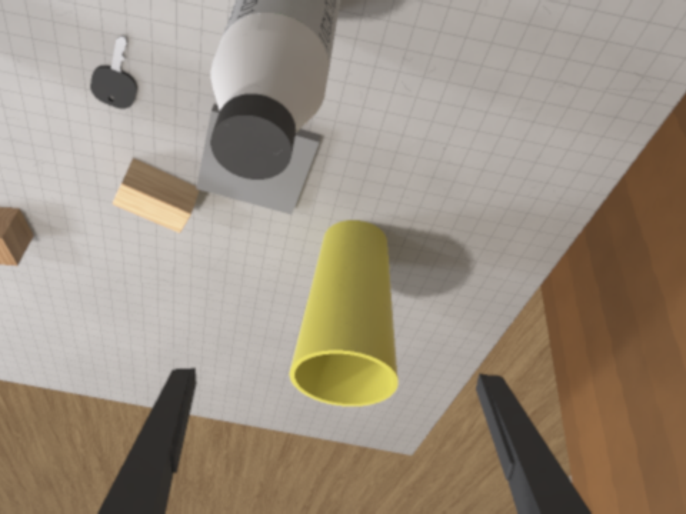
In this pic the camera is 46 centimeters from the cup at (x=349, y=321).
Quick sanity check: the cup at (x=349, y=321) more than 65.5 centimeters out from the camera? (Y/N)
N
